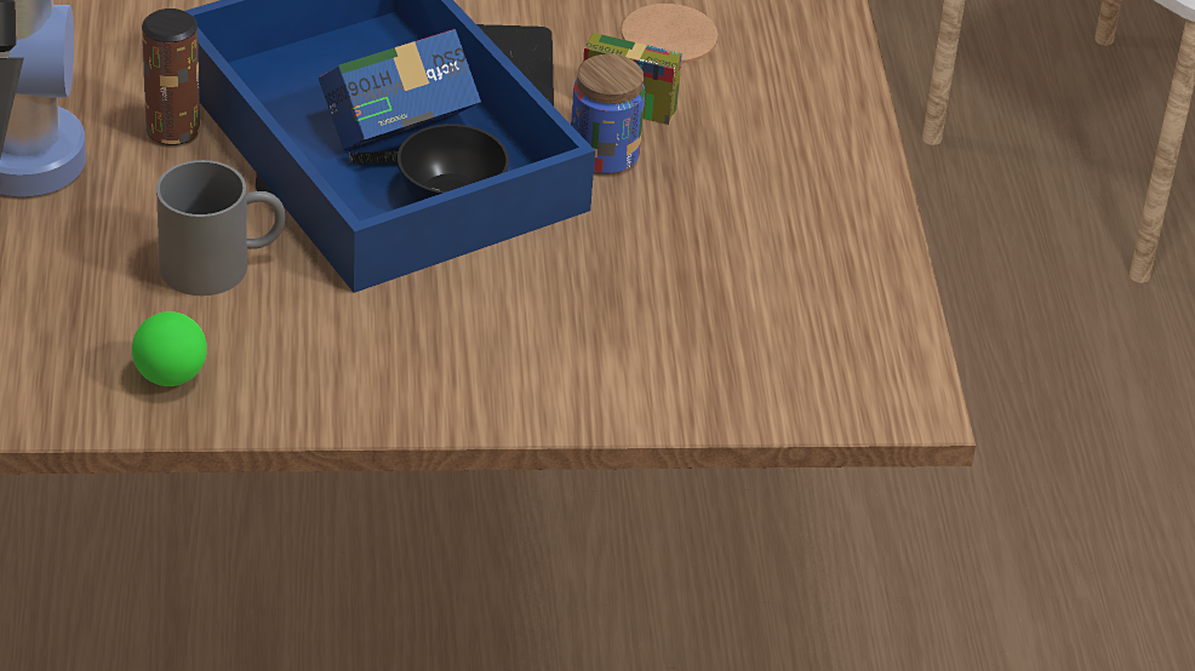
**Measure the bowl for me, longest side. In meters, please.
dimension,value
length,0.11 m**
0.11 m

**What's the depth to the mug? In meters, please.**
roughly 3.15 m

